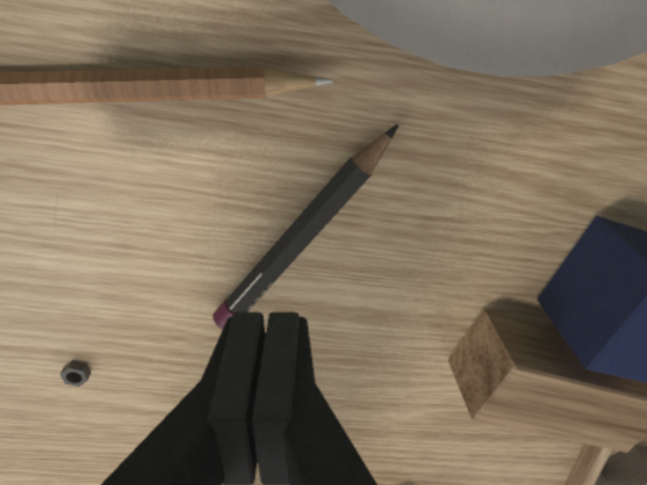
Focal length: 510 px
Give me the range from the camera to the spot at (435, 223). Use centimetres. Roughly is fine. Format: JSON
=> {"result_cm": 19}
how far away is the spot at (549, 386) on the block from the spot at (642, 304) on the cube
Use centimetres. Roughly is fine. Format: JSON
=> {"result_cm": 5}
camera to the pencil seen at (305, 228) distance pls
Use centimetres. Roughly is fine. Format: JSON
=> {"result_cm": 18}
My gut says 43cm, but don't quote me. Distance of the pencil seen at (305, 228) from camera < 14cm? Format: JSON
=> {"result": false}
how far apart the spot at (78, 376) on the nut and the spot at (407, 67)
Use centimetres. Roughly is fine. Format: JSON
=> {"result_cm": 18}
